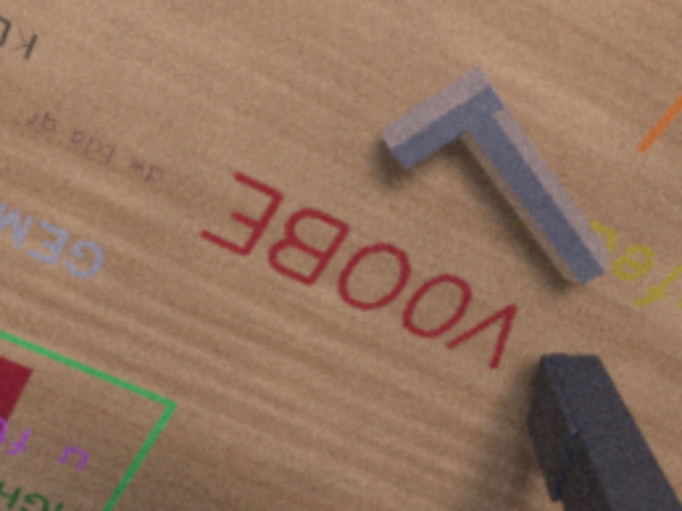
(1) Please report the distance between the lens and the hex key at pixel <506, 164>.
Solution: approx. 11.3 cm
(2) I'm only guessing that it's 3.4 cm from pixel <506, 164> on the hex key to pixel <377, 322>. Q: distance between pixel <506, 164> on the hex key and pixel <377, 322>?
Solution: approx. 3.6 cm
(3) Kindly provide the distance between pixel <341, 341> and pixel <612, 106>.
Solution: approx. 5.4 cm
